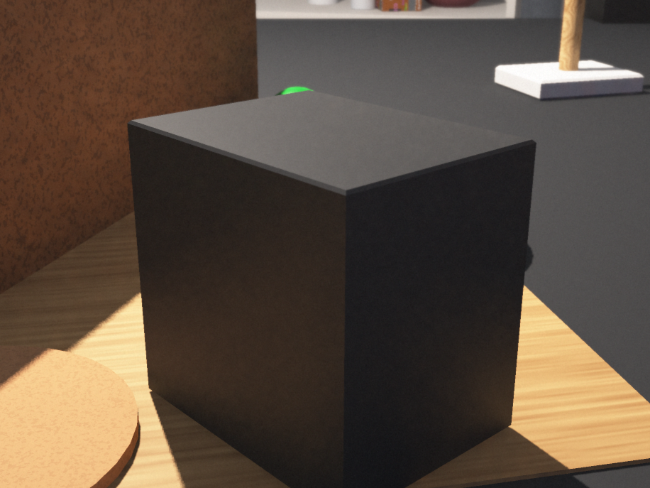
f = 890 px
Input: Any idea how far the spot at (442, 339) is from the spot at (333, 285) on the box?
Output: About 3.9 cm.
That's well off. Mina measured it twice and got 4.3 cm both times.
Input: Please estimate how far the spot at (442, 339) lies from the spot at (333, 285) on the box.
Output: 4.3 cm.
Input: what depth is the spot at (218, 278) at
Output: About 24.2 cm.
